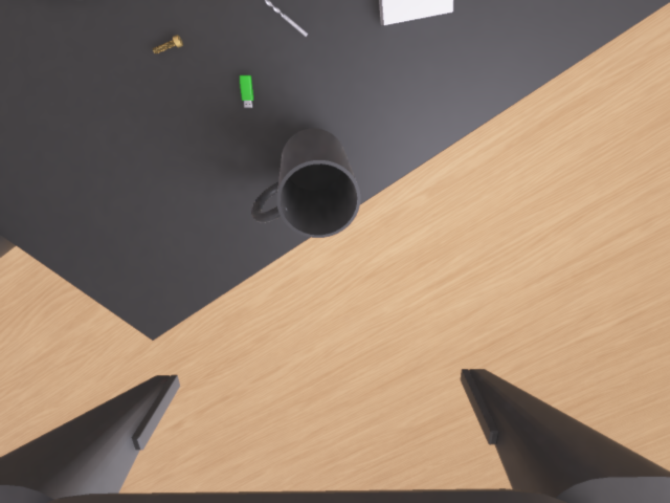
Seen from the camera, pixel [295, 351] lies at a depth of 175.5 centimetres.
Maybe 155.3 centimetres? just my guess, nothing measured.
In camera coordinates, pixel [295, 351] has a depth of 175.5 centimetres.
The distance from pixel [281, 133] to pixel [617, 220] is 168.9 centimetres.
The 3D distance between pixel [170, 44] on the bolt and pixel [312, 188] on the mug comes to 19.3 centimetres.
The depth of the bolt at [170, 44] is 33.1 centimetres.
